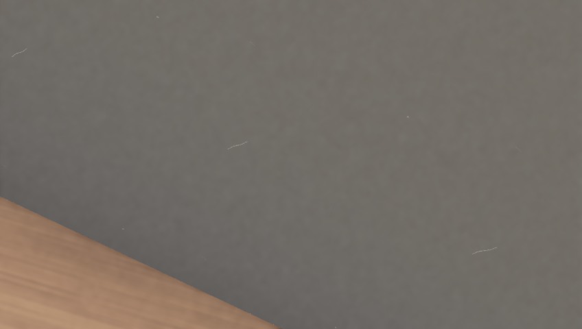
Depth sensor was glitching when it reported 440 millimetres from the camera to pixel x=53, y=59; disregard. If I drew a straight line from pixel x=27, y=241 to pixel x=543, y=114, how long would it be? ~204 millimetres
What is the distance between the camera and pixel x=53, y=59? ~332 millimetres
